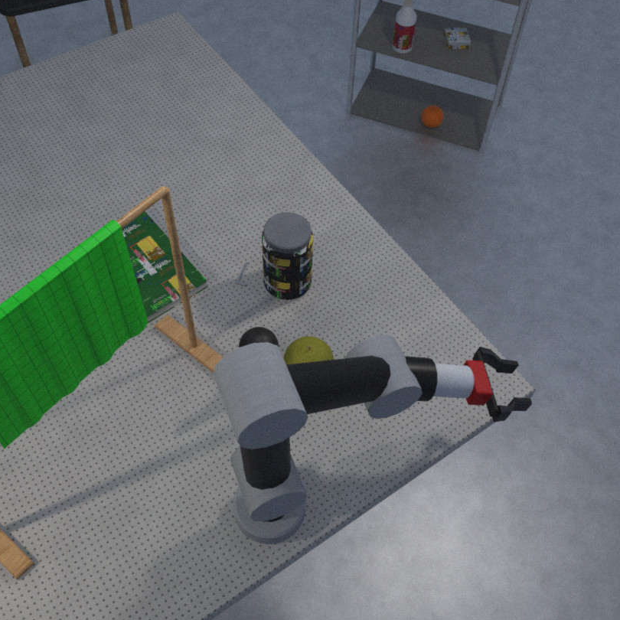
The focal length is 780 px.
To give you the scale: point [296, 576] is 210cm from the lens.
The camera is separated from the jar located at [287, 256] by 133.5cm.
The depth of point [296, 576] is 210cm.
